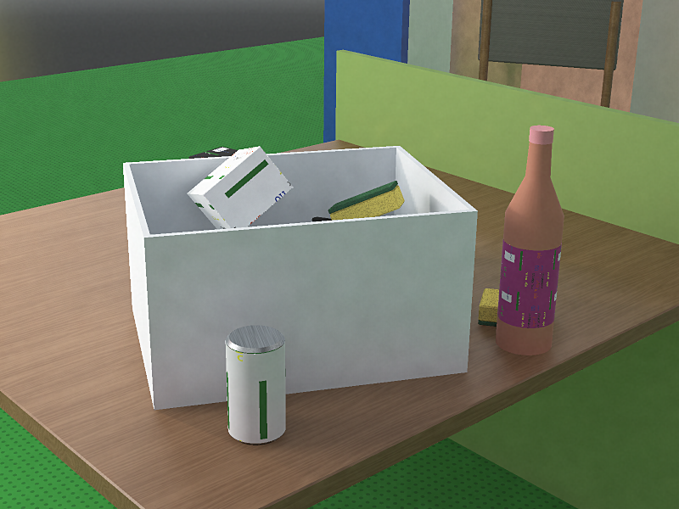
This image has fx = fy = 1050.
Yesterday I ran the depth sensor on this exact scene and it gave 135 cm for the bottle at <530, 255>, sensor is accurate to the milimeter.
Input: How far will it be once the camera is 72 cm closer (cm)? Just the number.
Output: 63
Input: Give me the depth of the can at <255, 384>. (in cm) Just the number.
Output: 115
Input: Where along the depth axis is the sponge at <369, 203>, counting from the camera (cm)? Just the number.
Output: 137
